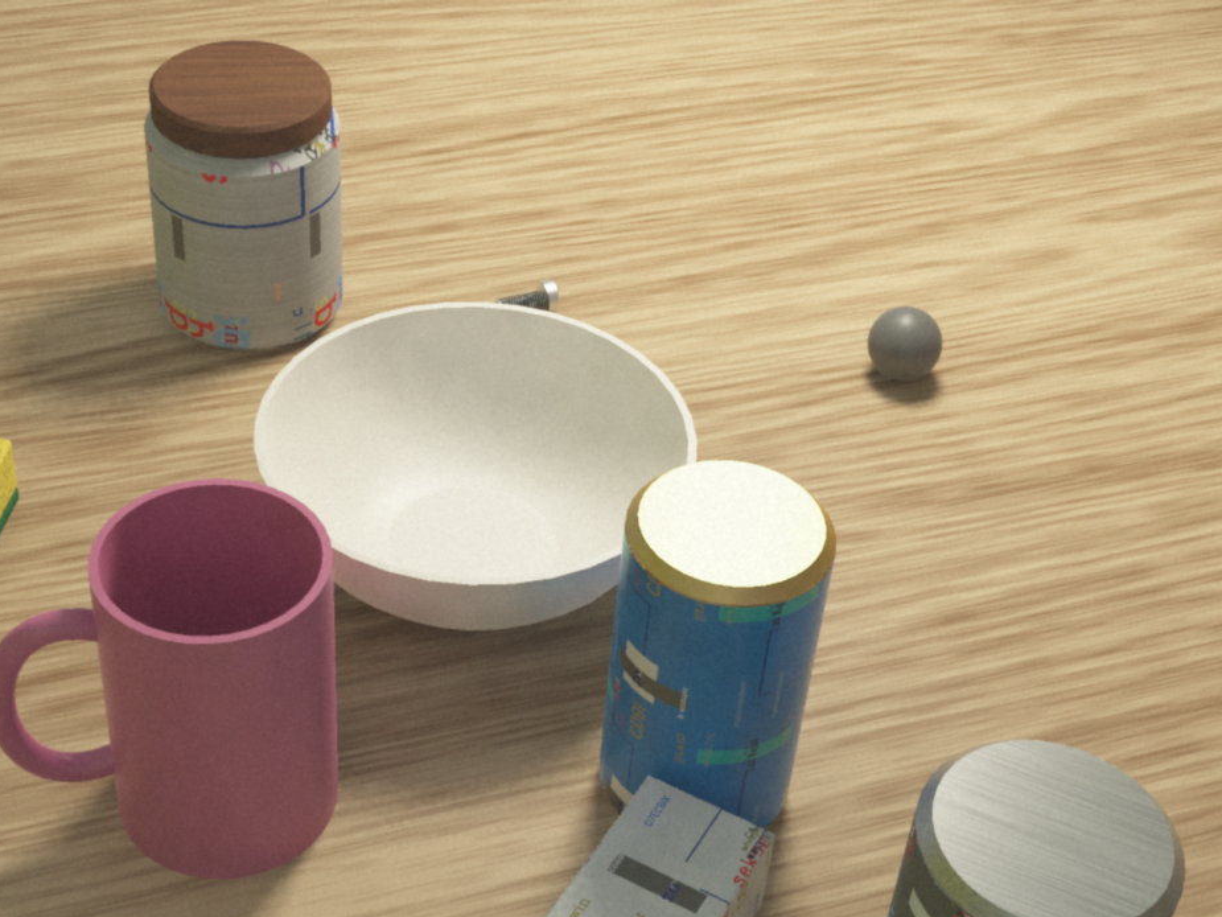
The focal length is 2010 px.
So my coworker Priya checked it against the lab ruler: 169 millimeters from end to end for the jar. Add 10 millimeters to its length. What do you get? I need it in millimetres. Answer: 179 millimeters
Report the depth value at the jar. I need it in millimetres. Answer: approx. 1054 millimeters
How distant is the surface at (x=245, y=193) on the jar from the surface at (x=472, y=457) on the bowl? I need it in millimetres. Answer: approx. 183 millimeters
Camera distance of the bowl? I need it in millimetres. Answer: approx. 1057 millimeters
